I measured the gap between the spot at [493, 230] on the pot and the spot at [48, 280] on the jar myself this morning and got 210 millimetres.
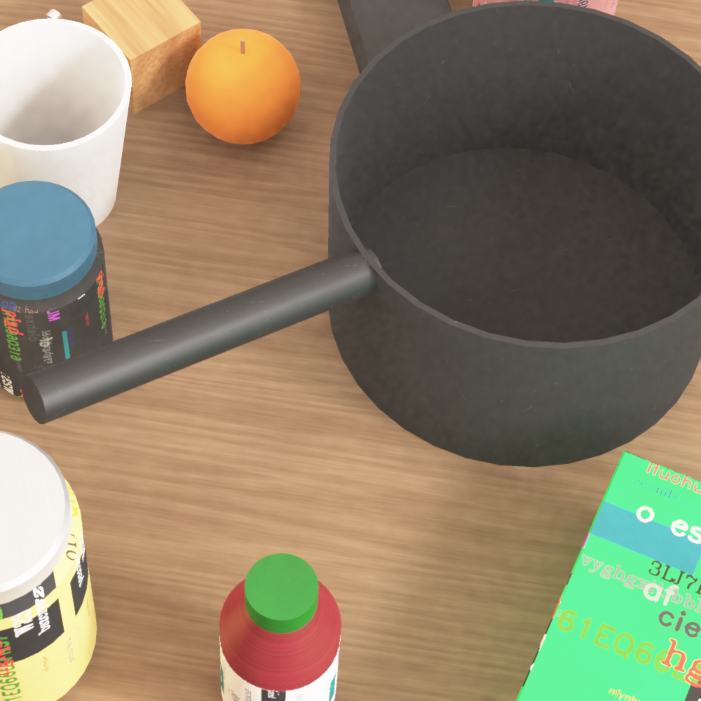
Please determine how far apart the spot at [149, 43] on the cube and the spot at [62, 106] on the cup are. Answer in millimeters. 46
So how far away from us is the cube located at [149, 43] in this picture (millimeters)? 888
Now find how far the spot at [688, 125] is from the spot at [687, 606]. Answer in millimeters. 208
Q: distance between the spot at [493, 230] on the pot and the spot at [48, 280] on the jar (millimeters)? 210
